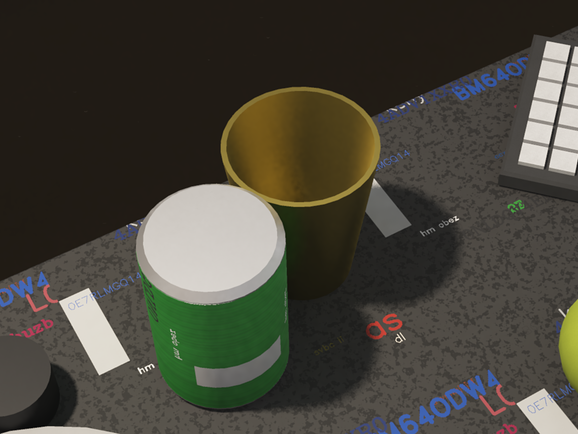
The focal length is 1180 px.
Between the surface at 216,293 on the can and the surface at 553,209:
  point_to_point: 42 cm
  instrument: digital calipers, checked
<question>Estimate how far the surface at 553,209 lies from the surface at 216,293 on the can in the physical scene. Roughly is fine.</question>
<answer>42 cm</answer>
